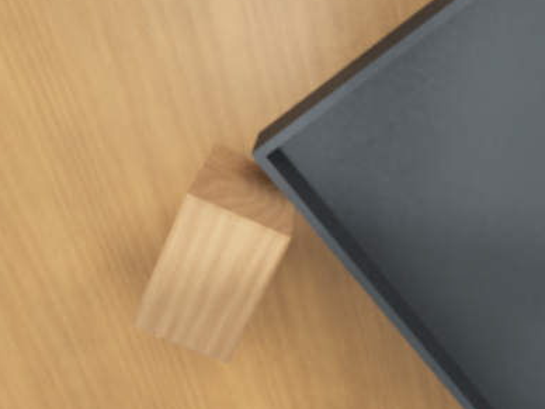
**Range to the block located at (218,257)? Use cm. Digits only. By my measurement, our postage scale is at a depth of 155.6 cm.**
16.8

